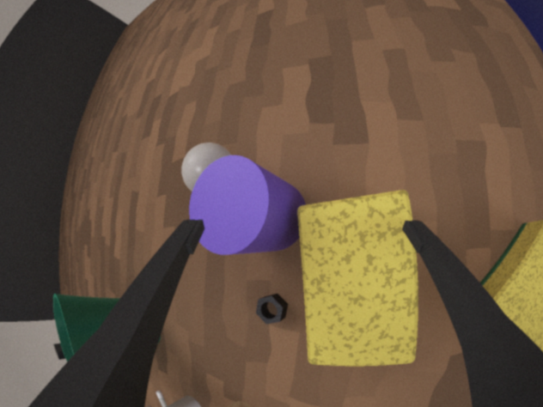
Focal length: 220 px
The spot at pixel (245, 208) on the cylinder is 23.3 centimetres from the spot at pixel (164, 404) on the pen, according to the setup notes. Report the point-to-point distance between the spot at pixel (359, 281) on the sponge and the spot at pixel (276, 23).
about 20.3 centimetres
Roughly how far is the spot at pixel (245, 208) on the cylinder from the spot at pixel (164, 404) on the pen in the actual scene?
23.3 centimetres
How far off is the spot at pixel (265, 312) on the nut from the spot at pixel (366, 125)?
about 11.5 centimetres
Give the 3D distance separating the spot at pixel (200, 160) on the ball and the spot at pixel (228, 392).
about 15.9 centimetres
